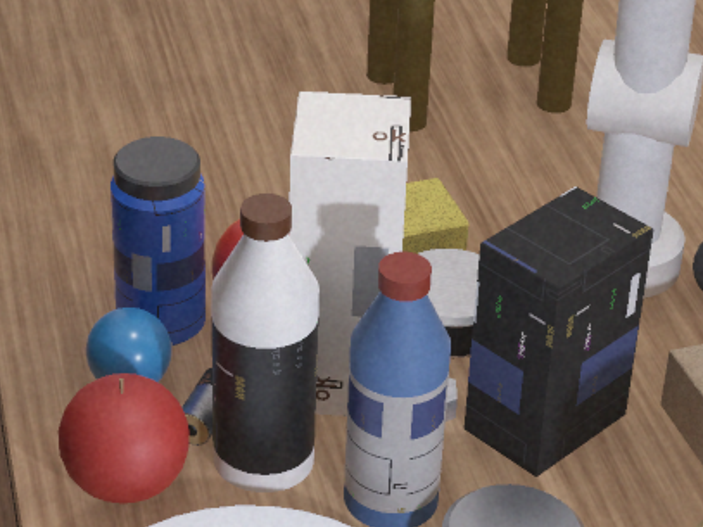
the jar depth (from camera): 130.1 cm
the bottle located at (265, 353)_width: 6.2 cm
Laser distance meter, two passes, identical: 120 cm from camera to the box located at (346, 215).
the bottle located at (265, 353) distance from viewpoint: 117.2 cm
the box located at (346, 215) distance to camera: 120 cm
